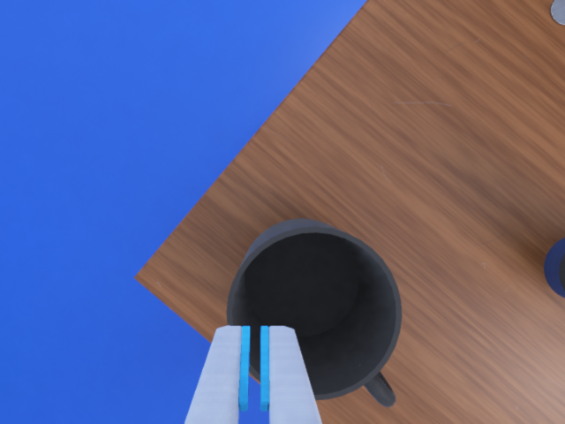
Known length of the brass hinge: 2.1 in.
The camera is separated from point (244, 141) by 41.4 in.
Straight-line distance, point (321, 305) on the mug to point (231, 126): 33.2 in.
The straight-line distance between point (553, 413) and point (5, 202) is 49.4 in.
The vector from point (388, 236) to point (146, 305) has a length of 36.9 in.
